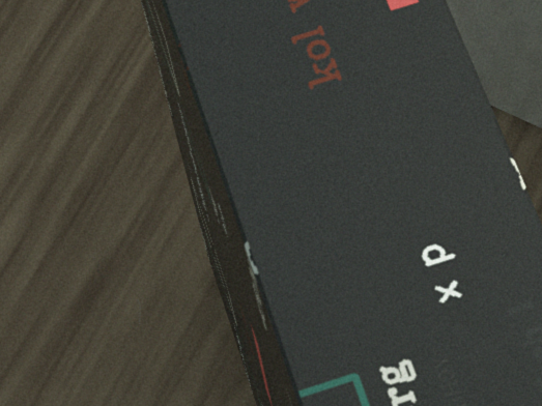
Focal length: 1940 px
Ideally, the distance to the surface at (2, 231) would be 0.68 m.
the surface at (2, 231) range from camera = 0.724 m
